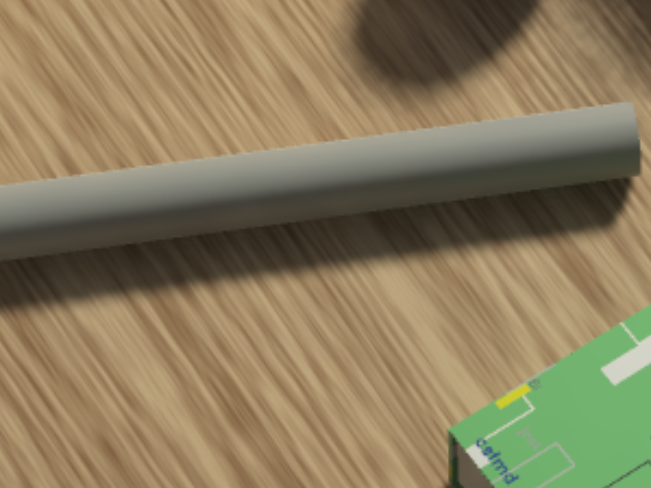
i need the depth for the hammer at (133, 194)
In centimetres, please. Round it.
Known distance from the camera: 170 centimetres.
170 centimetres
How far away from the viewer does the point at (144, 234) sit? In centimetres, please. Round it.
approximately 170 centimetres
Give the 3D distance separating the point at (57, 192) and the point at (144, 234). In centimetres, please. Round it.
approximately 3 centimetres
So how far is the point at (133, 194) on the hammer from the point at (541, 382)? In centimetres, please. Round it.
approximately 15 centimetres
